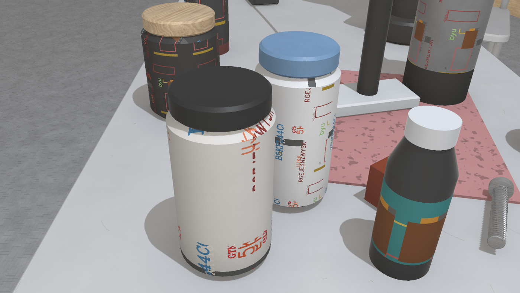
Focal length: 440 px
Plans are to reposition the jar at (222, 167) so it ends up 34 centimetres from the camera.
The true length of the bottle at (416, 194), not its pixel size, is 12 centimetres.
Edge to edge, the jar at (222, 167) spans 6 centimetres.
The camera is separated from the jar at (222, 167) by 25 centimetres.
